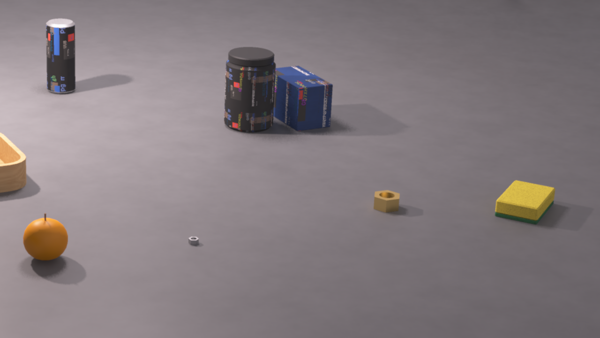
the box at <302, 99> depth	8ft
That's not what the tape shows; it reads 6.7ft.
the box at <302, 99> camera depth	6.7ft
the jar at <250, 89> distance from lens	6.6ft
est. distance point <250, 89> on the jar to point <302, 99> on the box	0.3ft
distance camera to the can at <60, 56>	7ft
